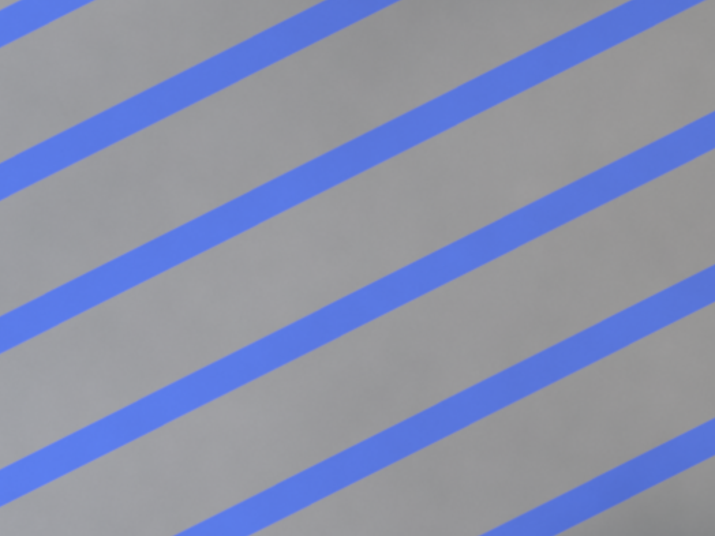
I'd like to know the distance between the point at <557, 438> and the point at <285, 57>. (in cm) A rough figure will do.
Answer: Approximately 16 centimeters.
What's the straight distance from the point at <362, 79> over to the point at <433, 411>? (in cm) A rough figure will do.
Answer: Approximately 11 centimeters.
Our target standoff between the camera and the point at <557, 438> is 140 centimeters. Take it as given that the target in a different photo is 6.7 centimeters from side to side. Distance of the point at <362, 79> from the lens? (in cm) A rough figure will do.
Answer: Approximately 143 centimeters.
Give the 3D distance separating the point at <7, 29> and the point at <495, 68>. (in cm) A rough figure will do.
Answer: Approximately 16 centimeters.
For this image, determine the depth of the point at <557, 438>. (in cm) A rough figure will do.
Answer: Approximately 143 centimeters.
